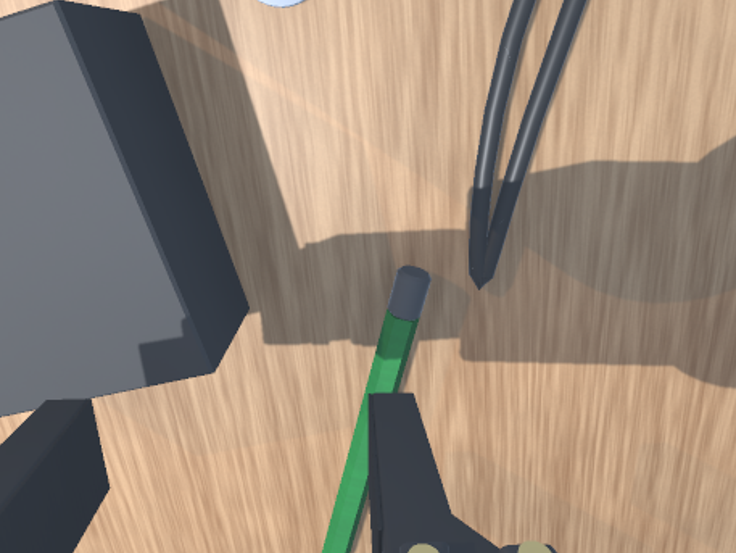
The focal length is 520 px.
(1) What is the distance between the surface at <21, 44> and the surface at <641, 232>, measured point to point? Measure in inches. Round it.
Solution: 6
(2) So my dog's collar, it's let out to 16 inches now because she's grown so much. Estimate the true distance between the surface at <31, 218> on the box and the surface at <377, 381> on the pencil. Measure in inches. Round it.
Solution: 4
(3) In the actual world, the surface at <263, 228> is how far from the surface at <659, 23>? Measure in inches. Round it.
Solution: 5
